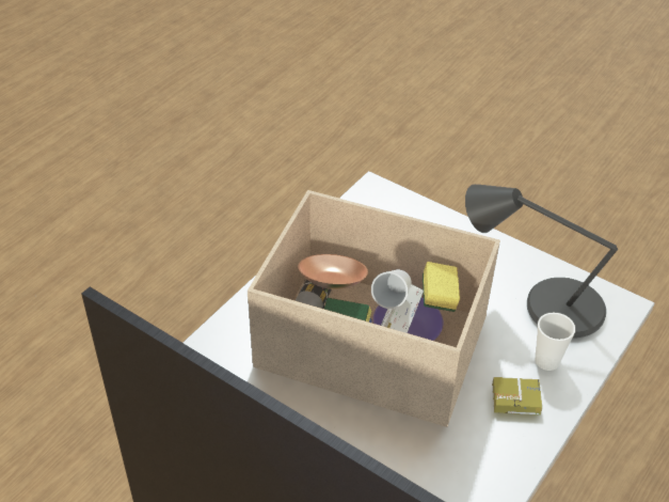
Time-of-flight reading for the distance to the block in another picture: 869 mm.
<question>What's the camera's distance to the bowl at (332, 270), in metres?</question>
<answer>1.93</answer>
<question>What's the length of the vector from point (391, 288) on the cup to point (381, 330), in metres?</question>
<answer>0.19</answer>
